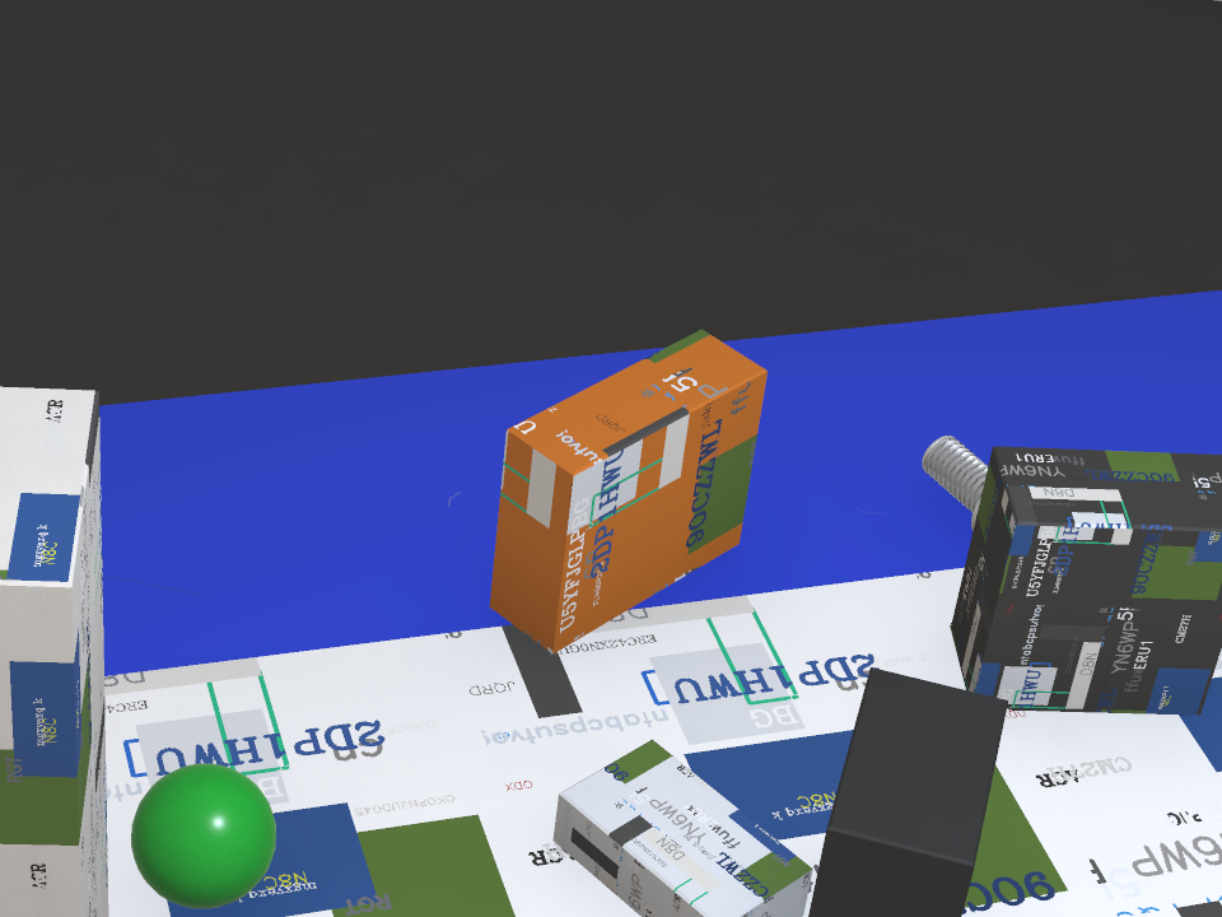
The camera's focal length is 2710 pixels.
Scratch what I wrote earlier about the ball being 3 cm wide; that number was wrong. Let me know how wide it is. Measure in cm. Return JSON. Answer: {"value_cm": 3.9}
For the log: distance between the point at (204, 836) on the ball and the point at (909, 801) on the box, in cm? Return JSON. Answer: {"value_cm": 18.9}
